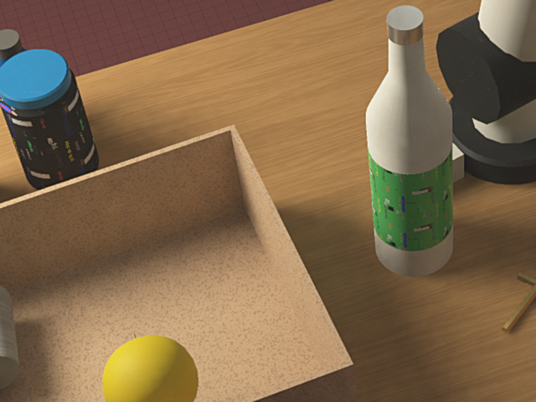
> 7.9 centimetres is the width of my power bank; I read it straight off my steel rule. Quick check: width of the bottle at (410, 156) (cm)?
about 7.4 centimetres
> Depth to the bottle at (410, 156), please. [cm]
about 119.8 centimetres
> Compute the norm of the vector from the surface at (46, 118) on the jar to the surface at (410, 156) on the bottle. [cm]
about 38 centimetres
